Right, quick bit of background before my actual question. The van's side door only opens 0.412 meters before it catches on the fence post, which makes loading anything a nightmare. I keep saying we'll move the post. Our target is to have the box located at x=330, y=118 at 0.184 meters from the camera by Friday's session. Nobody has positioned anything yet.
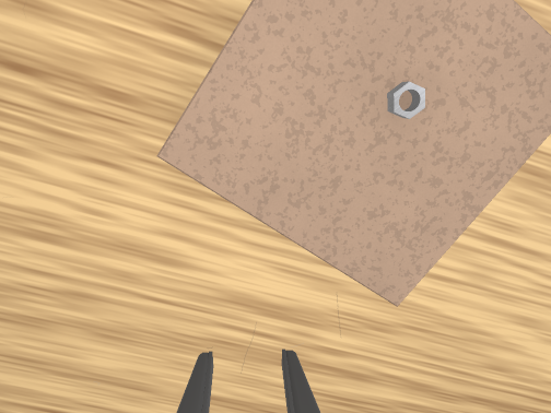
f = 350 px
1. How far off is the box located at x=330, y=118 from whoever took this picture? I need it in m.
0.15
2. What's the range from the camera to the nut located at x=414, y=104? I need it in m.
0.149
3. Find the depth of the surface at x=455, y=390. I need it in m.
0.287
